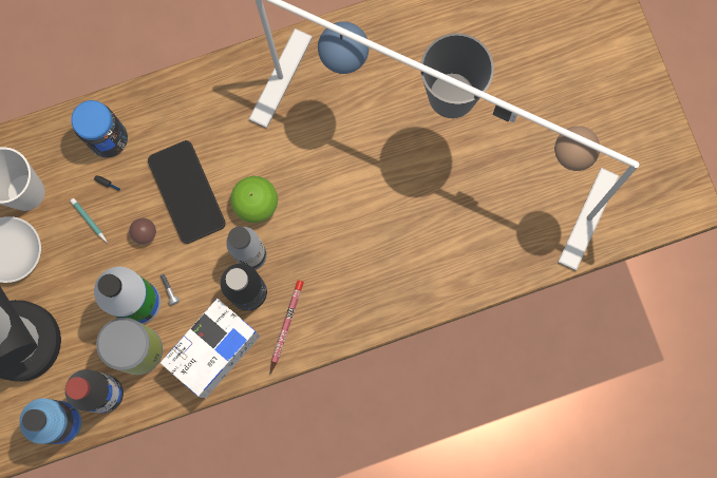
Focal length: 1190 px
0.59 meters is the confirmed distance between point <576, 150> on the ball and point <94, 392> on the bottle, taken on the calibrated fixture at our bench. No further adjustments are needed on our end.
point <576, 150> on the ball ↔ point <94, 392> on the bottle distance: 0.59 meters
